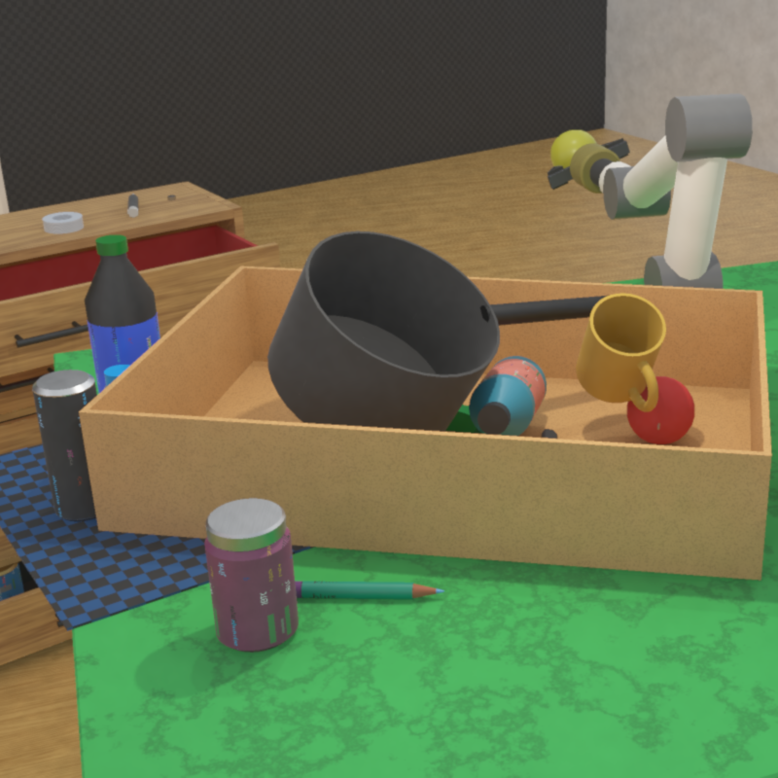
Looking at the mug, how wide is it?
7.3 centimeters
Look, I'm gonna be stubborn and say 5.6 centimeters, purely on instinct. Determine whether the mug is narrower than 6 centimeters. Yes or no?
no
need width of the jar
6.3 centimeters
